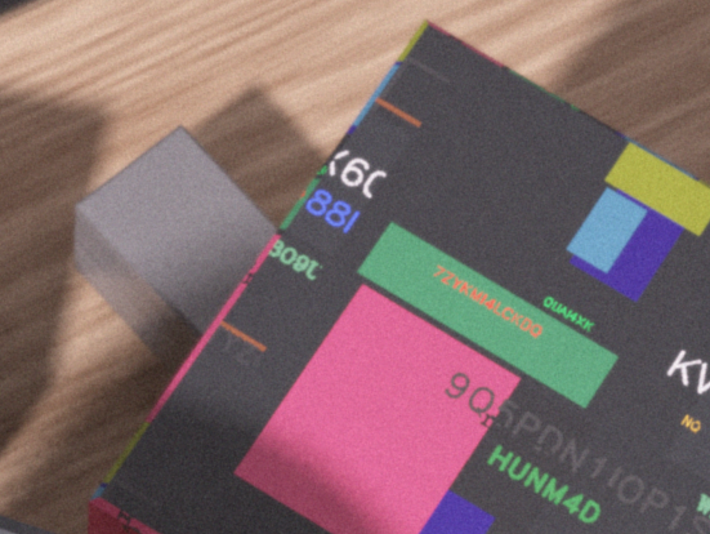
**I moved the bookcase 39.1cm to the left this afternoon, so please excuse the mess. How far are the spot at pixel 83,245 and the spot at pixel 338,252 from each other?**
About 8.3cm.

